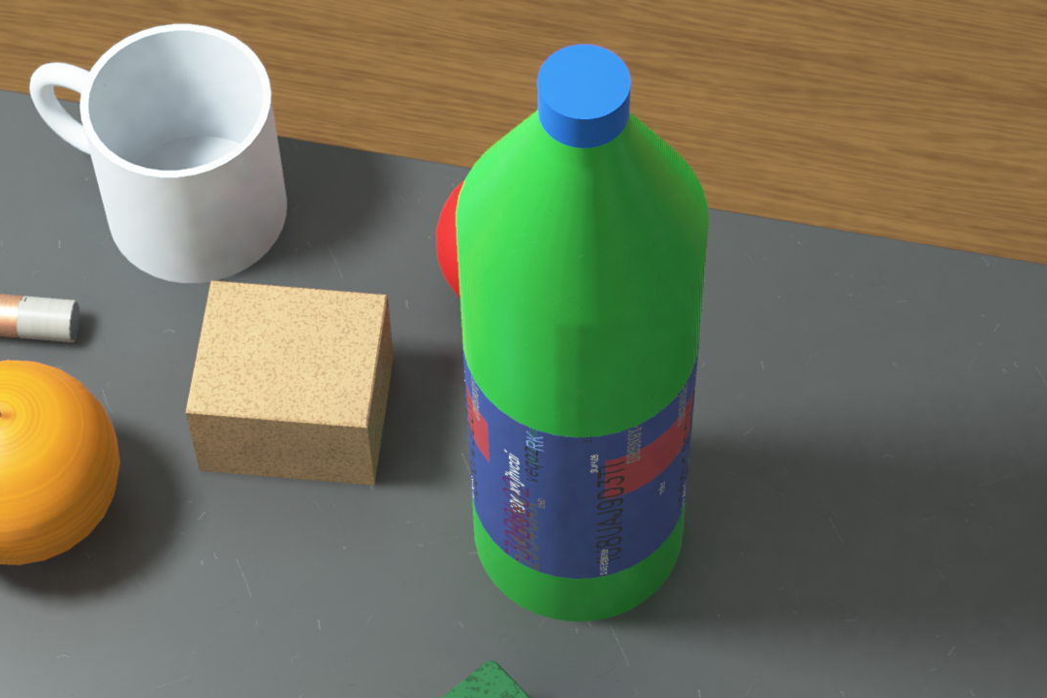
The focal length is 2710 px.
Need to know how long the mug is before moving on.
113 mm
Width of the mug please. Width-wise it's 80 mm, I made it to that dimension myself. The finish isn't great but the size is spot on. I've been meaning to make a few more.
80 mm
